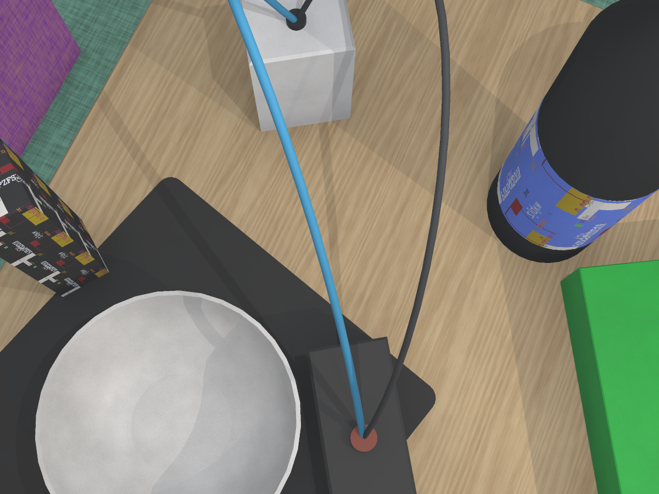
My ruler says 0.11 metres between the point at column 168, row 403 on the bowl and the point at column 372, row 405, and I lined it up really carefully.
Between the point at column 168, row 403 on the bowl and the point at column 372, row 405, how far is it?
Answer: 0.11 metres.
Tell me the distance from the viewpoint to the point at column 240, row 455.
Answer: 0.43 metres.
